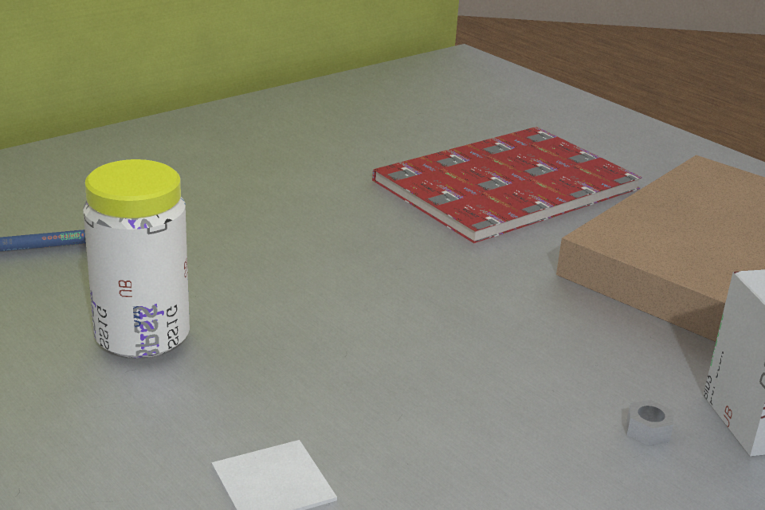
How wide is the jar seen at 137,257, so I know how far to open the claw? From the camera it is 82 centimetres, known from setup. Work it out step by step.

Distance ≈ 82.0 cm, as given
Edge pixels: (88, 260), (186, 256)
Apparent size = √((186 - 88)² + (260 - 256)²) = 98 px
Focal length ≈ 1100 px
Actual size = distance · apparent size / focal length = 82.0 · 98 / 1100 = 7.3 cm
